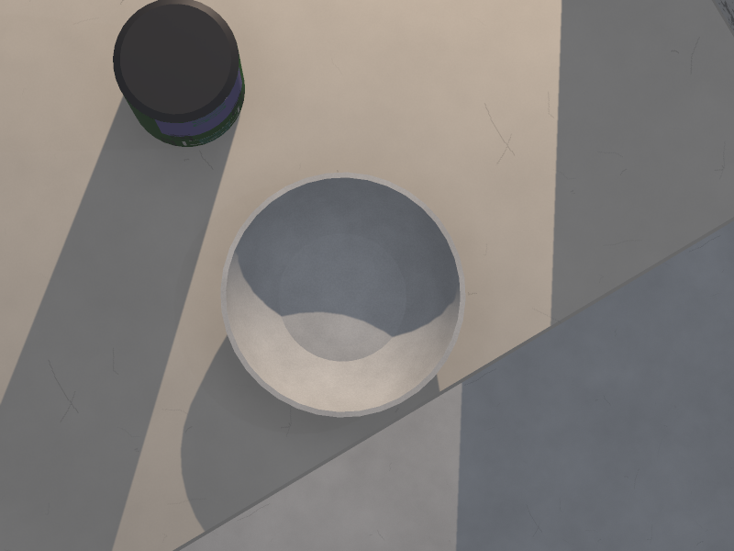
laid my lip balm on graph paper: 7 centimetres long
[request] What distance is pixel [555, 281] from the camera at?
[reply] About 139 centimetres.
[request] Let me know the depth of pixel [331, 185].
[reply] About 136 centimetres.
